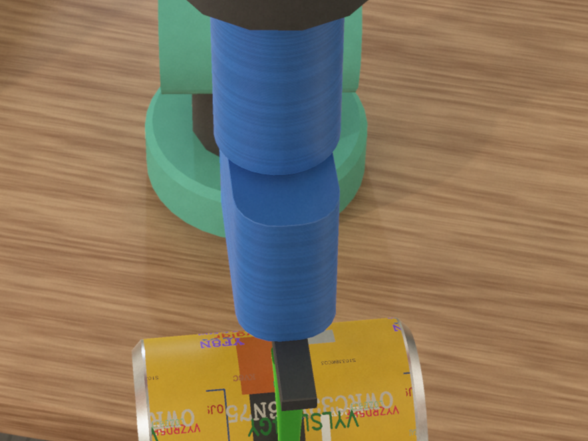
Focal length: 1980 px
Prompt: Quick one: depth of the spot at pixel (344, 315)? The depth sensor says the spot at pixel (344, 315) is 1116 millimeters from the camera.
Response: It's 1116 millimeters away.

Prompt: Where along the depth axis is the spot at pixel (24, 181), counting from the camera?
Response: 1179 millimeters.

